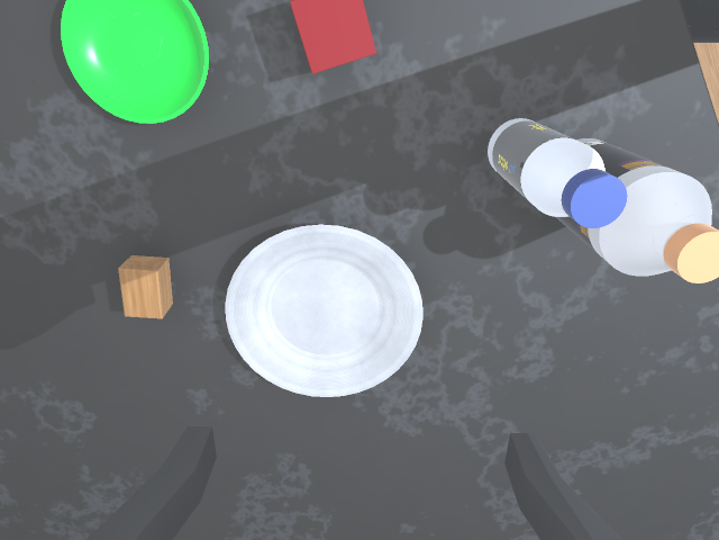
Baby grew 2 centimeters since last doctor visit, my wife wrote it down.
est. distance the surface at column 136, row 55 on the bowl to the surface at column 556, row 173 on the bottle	31 centimeters
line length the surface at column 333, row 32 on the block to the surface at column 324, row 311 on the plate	23 centimeters
